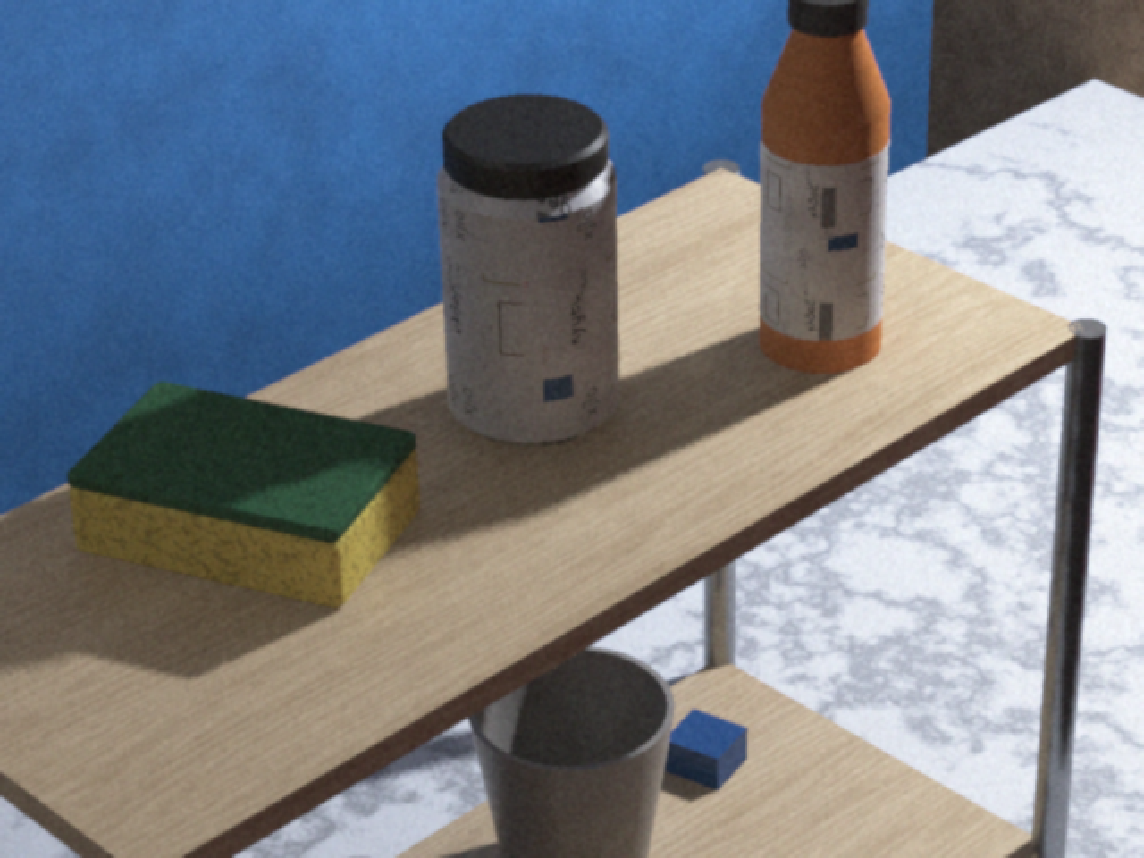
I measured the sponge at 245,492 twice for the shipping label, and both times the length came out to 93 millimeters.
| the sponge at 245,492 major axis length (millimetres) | 93 |
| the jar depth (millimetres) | 881 |
